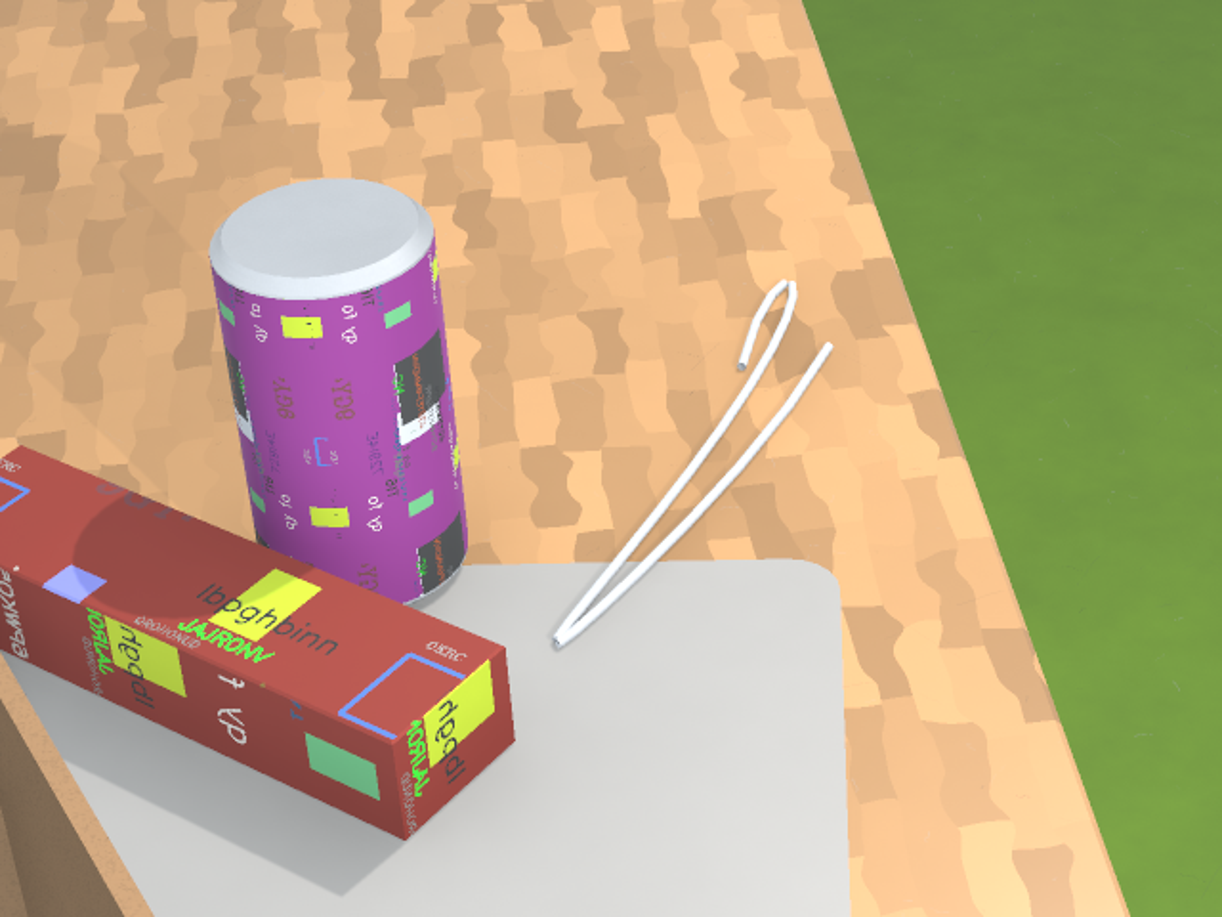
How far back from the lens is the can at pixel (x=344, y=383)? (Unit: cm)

80.1 cm.

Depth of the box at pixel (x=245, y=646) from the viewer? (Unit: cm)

78.6 cm.

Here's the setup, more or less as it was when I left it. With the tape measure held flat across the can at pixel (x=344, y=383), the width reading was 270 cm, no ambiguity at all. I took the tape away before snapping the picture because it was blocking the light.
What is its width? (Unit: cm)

That 270 cm doesn't fit this picture. I'd estimate 6.4 cm.

